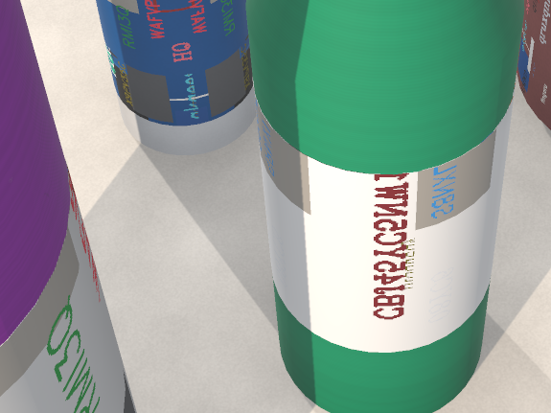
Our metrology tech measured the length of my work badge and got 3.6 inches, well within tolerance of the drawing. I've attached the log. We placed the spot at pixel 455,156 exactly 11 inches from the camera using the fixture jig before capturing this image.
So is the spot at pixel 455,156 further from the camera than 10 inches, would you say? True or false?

True.

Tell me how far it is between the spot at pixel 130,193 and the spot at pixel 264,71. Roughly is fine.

6 inches.

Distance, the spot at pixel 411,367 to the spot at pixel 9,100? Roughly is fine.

7 inches.

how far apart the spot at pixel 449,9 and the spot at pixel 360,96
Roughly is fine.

1 inch.

